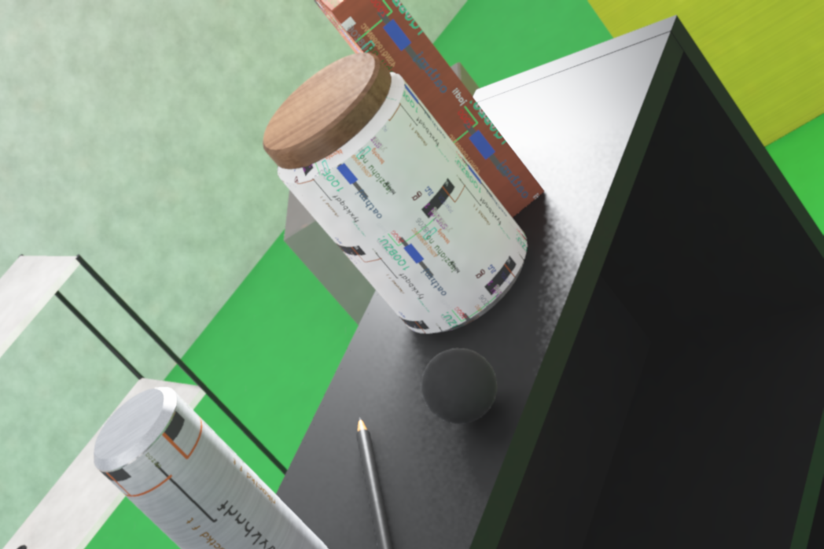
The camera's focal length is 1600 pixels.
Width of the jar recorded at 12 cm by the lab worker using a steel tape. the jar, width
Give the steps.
True size ≈ 12.0 cm (as stated)
There's nothing to calculate: the width is 12.0 cm.
